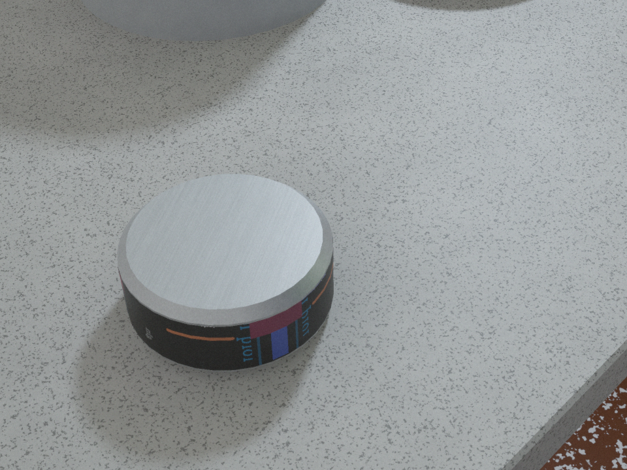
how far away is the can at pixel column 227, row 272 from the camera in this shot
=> 37.2 centimetres.
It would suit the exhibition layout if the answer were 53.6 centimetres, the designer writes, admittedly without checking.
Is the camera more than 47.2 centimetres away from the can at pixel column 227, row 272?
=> No.
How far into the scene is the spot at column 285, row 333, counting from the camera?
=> 37.2 centimetres.
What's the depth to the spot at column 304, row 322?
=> 37.7 centimetres.
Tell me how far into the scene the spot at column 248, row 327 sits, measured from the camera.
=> 36.1 centimetres.
